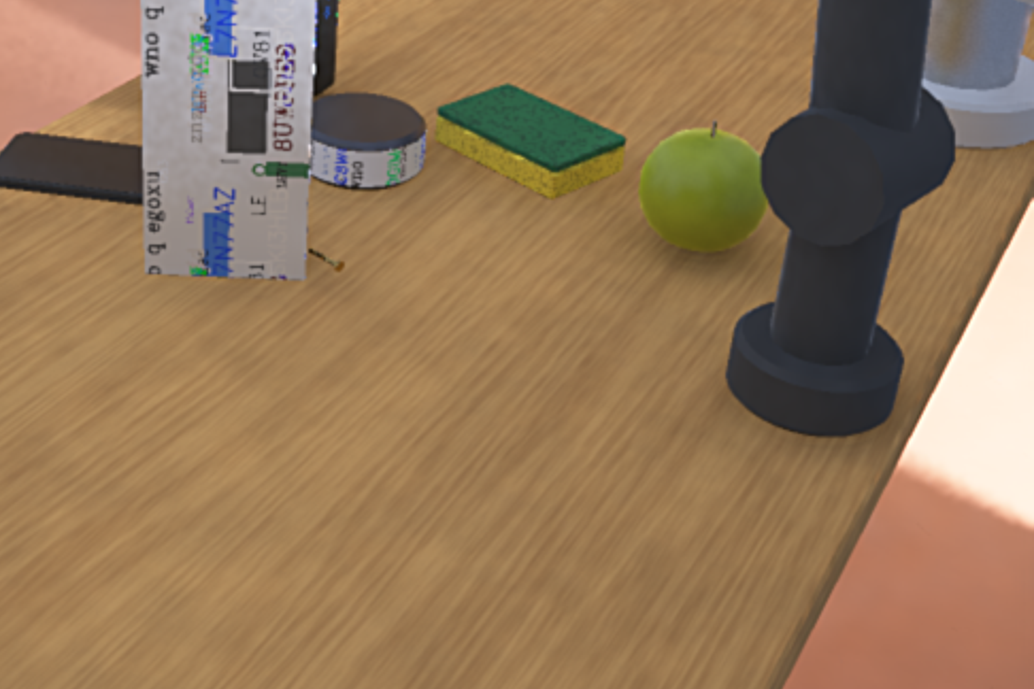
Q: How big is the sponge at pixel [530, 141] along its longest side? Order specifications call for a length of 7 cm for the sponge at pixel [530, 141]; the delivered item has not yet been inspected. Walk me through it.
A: Distance ≈ 114.1 cm
Edge pixels: (449, 104), (606, 176)
Apparent size = √((606 - 449)² + (176 - 104)²) = 173 px
Focal length ≈ 1700 px
Physical size = distance × apparent size / focal length = 114.1 × 173 / 1700 = 11.6 cm
